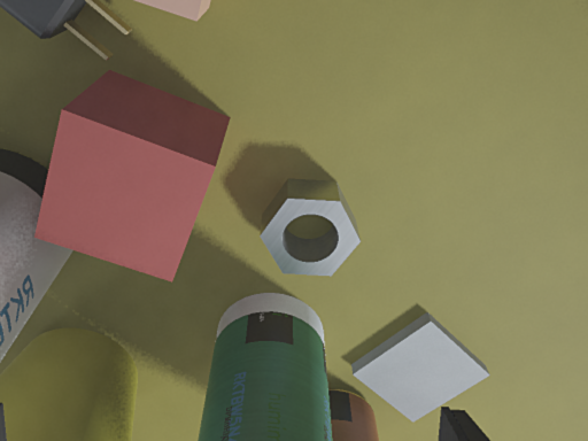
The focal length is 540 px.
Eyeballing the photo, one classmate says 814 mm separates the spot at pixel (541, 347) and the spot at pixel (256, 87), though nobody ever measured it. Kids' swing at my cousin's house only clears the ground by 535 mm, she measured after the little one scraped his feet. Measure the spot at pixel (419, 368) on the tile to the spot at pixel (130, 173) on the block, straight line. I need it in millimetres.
190 mm

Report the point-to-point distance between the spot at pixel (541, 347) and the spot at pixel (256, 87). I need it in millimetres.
209 mm

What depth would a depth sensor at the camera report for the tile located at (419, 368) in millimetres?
291 mm

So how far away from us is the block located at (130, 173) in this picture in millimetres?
185 mm

